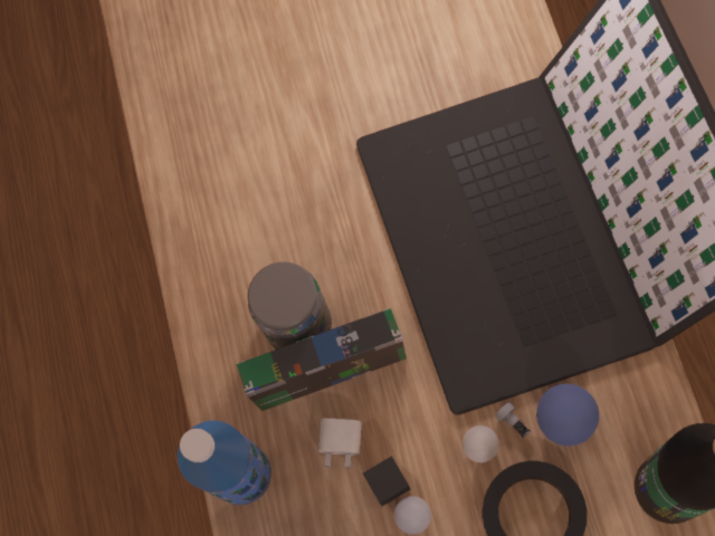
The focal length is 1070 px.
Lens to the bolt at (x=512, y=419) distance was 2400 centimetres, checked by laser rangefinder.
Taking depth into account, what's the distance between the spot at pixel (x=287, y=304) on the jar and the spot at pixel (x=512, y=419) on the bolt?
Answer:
around 27.9 centimetres
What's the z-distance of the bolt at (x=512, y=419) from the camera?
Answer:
It looks closer to 117.5 centimetres, so I'd double-check that 2400 centimetres.
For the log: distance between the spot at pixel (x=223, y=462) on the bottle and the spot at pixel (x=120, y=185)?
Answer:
around 109.1 centimetres
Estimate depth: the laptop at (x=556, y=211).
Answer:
around 125.1 centimetres
